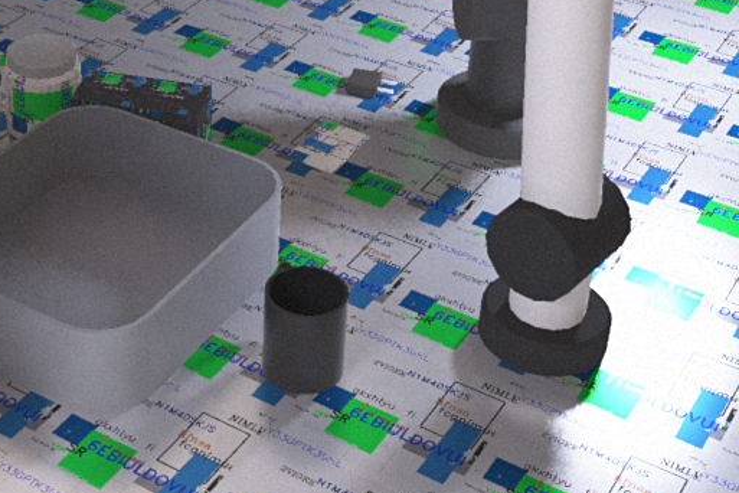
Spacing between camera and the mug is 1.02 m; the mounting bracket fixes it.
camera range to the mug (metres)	1.02
